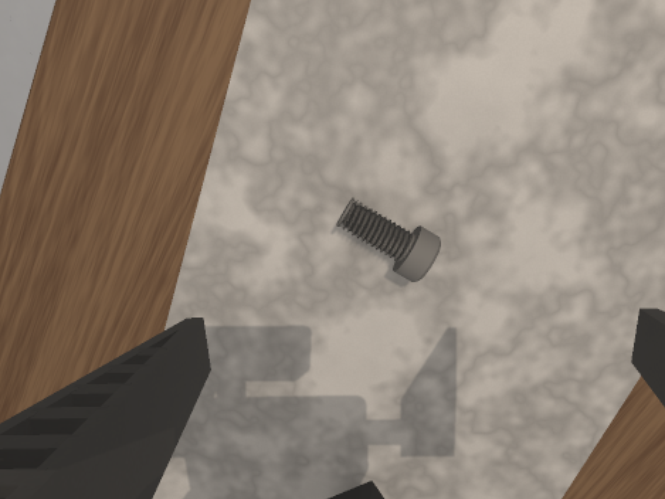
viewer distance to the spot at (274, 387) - 28.3cm
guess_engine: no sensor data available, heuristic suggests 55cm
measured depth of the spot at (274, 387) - 28.3cm
